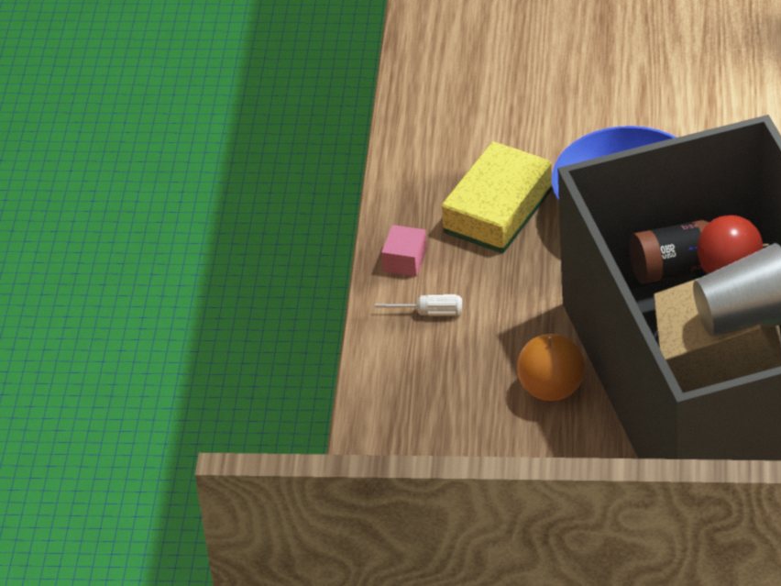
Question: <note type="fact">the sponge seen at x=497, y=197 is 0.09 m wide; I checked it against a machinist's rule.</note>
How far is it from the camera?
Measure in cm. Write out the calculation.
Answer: Real size = 9.0 cm (from the question)
Endpoints: (466, 173), (527, 220)
Size in the image = √((527 − 466)² + (220 − 173)²) = 77 px
Focal length ≈ 3040 px
Distance from the camera = focal length × real size ÷ size in the image = 3040 × 9.0 ÷ 77 = 355.3 cm
